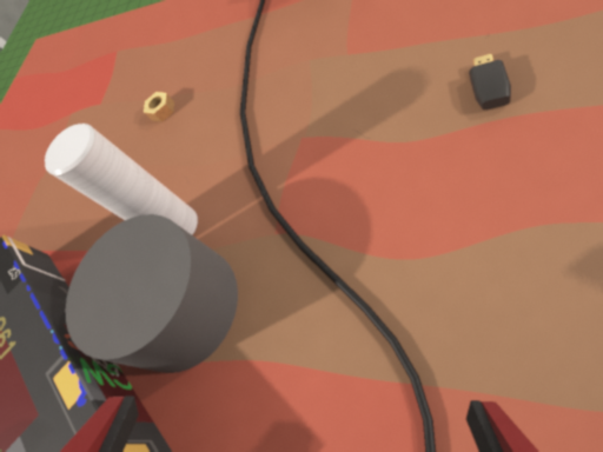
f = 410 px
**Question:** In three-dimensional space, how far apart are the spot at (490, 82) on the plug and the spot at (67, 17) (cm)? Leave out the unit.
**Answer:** 38

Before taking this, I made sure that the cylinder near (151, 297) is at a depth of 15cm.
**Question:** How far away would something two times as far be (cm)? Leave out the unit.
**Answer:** 30

